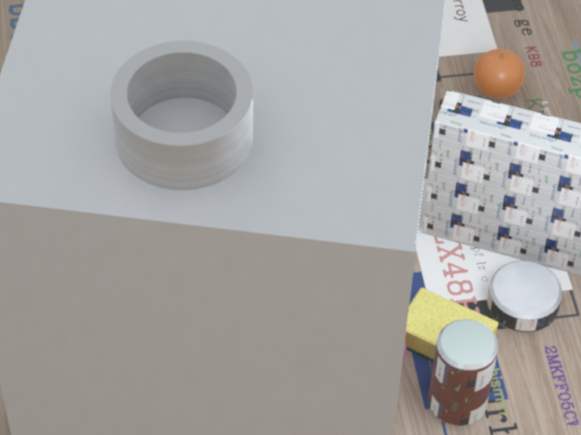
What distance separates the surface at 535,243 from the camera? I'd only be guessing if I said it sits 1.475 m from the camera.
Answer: 2.038 m
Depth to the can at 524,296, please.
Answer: 1.994 m
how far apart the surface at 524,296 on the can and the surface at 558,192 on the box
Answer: 0.13 m
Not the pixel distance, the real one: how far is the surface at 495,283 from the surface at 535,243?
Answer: 0.077 m
